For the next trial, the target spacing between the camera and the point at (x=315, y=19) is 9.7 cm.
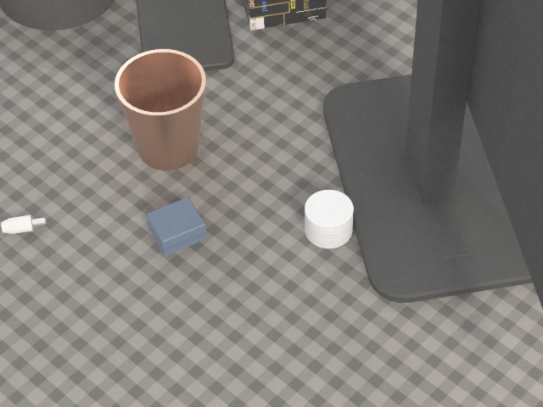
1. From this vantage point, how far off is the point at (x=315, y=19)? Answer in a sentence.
The point at (x=315, y=19) has a depth from the camera of 119.2 cm.
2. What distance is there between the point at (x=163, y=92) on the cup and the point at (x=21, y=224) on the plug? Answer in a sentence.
Measured point to point, the point at (x=163, y=92) on the cup and the point at (x=21, y=224) on the plug are 15.5 cm apart.
